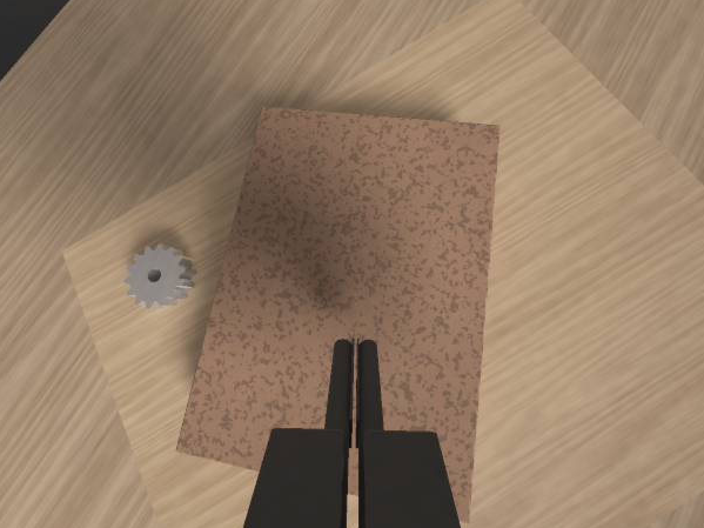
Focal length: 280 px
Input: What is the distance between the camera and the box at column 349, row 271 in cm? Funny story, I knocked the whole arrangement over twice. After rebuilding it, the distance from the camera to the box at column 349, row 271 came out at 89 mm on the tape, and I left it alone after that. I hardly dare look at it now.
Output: 8.9 cm.
